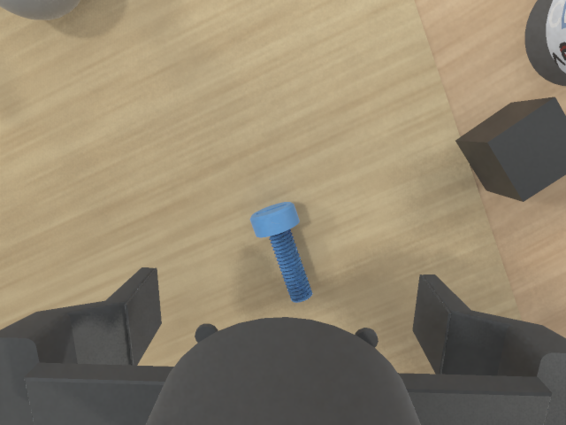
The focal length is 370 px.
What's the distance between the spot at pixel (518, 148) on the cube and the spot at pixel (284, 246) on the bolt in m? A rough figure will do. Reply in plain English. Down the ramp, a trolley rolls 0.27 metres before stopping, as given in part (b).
Between the spot at pixel (518, 148) on the cube and the spot at pixel (284, 246) on the bolt, the distance is 0.11 metres.
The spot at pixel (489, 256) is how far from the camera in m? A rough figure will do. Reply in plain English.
The camera is separated from the spot at pixel (489, 256) by 0.2 metres.
